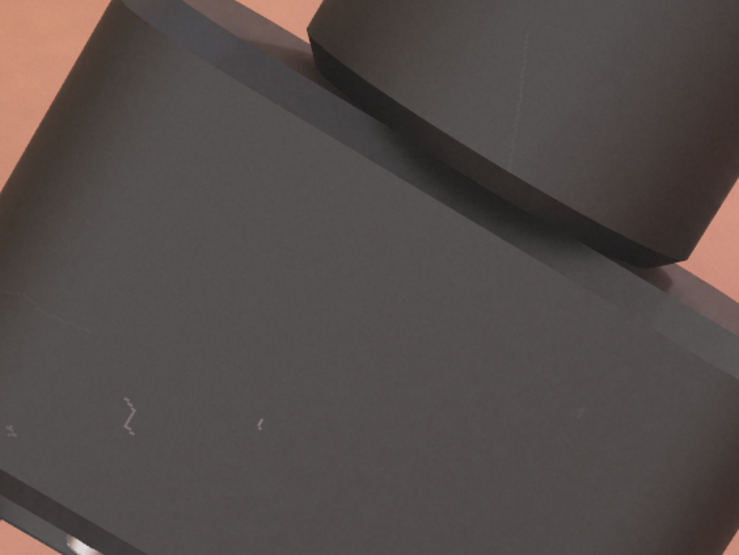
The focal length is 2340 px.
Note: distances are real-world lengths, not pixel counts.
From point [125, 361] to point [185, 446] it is 1.1cm.
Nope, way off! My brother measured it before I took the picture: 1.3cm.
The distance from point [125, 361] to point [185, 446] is 1.3cm.
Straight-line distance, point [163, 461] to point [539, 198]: 5.7cm.
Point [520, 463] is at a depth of 29.1cm.
